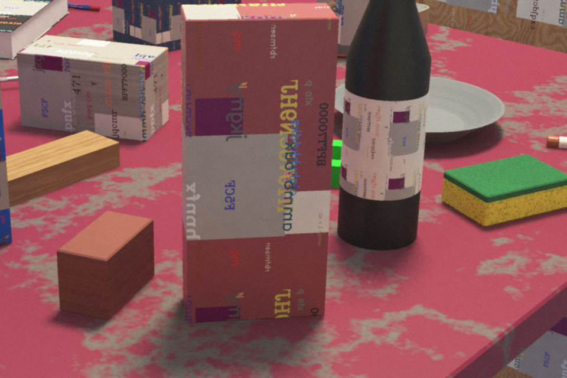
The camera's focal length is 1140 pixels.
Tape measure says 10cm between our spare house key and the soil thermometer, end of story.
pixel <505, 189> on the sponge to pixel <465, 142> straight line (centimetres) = 17
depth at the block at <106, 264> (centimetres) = 71
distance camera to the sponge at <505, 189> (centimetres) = 87
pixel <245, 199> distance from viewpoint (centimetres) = 70
